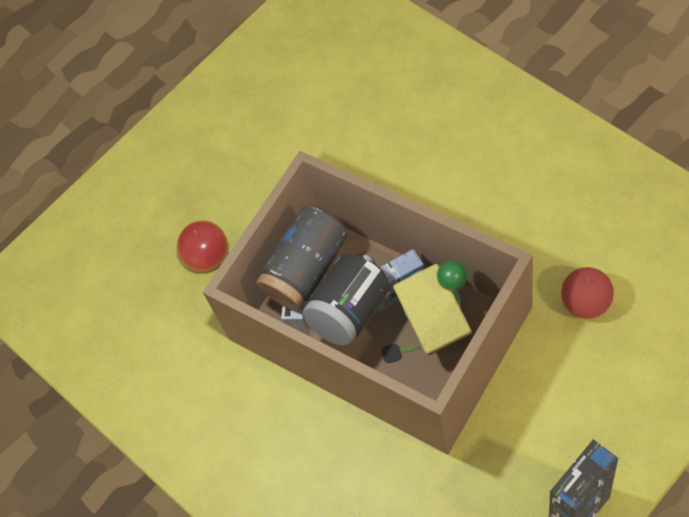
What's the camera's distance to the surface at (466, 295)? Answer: 5.8 feet from the camera.
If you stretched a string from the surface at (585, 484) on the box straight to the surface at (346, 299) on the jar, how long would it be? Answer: roughly 1.3 feet
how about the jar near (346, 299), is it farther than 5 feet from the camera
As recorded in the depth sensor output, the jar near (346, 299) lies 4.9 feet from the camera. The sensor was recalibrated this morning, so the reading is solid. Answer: Nope.
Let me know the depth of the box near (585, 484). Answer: That's 4.4 feet.
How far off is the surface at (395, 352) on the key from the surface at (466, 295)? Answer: Straight line: 0.4 feet.
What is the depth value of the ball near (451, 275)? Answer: 4.9 feet from the camera.
